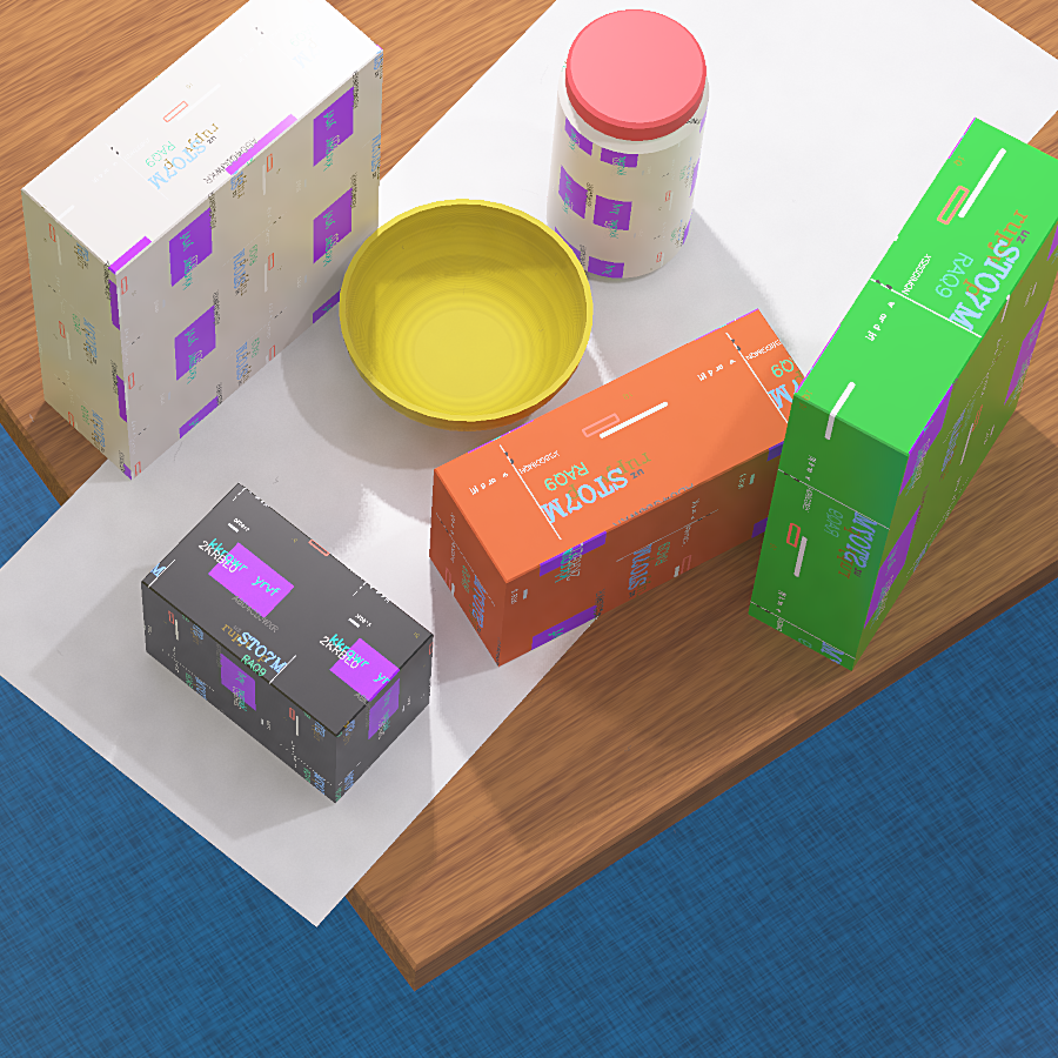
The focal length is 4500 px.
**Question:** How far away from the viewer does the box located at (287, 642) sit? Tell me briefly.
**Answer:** About 2.03 metres from the camera.

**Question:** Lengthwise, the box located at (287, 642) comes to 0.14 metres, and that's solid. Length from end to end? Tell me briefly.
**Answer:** 0.14 metres.

